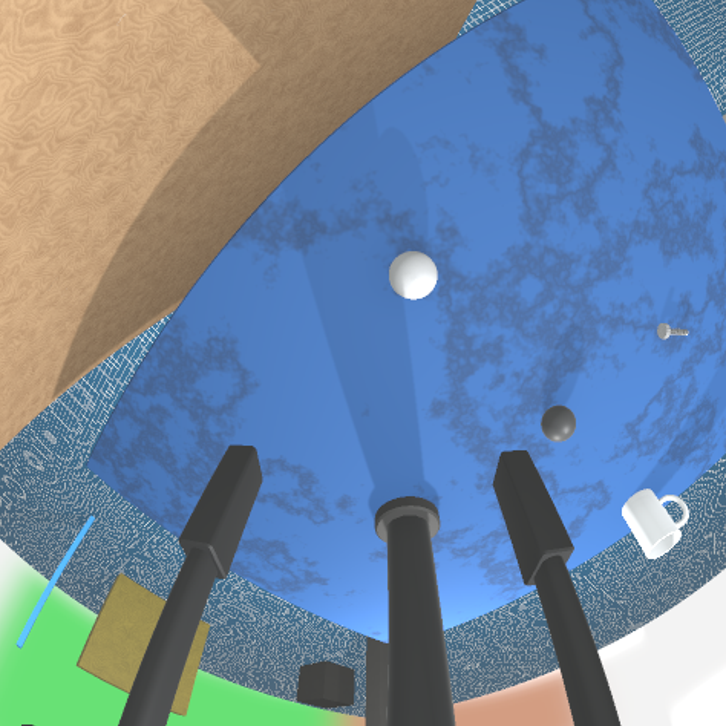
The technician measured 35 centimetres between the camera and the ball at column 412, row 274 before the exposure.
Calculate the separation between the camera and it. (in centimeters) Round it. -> 35
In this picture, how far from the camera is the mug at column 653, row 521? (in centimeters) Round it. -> 48
